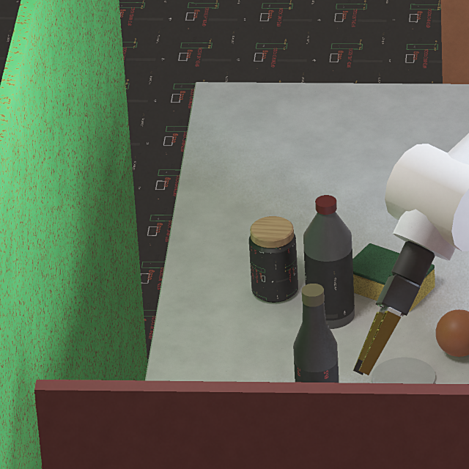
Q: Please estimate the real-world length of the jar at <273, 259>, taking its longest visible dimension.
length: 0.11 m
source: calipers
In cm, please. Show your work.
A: Real size = 11.0 cm (given)
No estimate is needed, so the answer is 11.0 cm.
